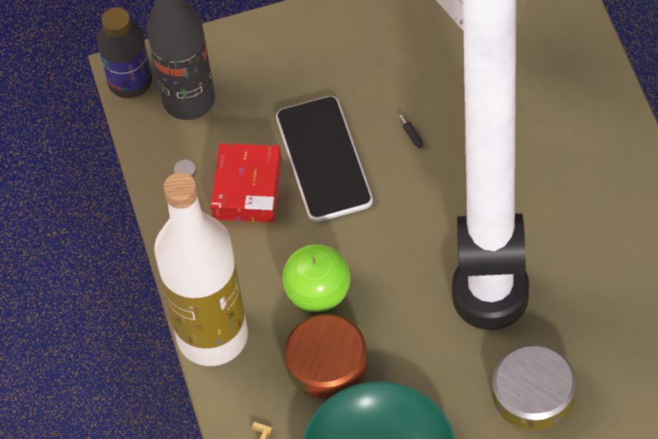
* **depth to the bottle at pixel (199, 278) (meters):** 2.2
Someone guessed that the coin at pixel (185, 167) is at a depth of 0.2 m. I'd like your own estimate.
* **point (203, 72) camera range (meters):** 2.5
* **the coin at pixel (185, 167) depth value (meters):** 2.5
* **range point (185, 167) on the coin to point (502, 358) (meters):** 0.4
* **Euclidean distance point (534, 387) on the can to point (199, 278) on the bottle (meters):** 0.4
